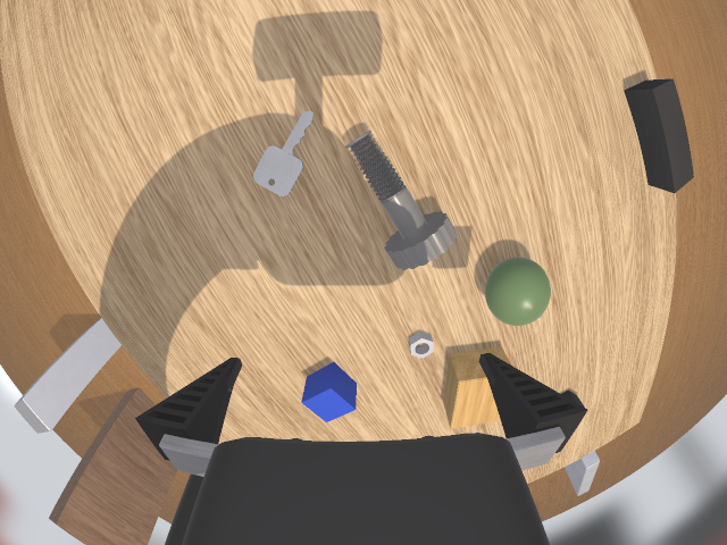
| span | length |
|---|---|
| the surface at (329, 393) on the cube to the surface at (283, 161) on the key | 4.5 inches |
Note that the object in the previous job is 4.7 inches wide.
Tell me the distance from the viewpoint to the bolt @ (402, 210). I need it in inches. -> 4.4
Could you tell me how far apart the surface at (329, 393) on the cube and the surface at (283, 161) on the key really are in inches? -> 4.5
